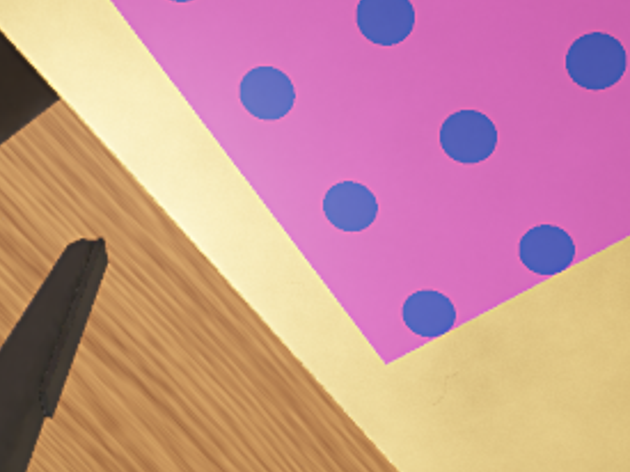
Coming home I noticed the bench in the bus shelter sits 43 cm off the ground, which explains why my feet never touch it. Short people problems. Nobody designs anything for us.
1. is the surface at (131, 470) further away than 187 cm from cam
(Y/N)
N
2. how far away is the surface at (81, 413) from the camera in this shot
135 cm
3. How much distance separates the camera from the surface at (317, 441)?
130 cm
